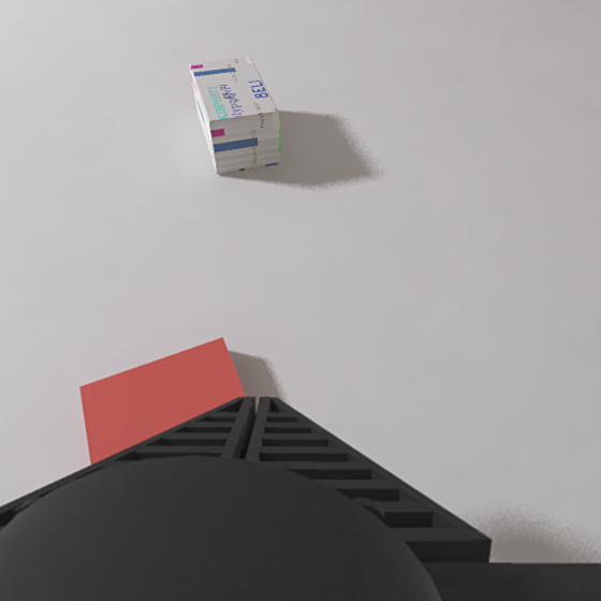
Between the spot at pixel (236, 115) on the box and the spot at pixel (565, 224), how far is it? The direct distance between the spot at pixel (236, 115) on the box and the spot at pixel (565, 224) works out to 17.6 cm.
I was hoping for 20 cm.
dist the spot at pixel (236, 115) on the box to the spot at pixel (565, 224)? The distance from the spot at pixel (236, 115) on the box to the spot at pixel (565, 224) is 17.6 cm.
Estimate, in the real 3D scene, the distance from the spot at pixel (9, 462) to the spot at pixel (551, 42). A straight line from the spot at pixel (9, 462) to the spot at pixel (551, 42) would be 45.1 cm long.
